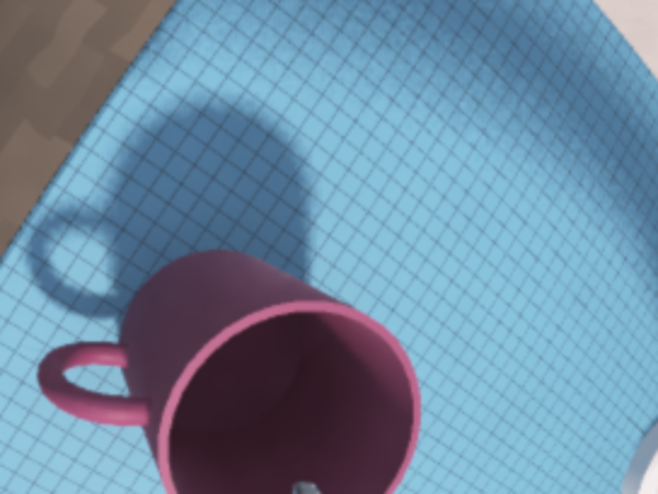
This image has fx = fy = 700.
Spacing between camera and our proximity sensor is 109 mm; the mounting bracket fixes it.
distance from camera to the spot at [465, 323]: 371 mm
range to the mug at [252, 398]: 325 mm
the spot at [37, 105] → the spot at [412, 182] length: 888 mm
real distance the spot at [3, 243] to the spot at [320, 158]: 897 mm
